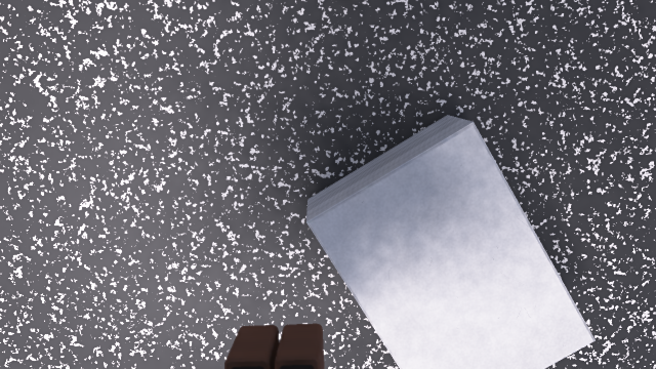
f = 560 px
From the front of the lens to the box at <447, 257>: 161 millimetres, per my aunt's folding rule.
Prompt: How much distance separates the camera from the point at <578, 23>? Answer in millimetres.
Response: 182

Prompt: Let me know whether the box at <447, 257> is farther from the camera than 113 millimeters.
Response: Yes

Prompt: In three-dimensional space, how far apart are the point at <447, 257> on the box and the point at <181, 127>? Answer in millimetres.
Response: 94

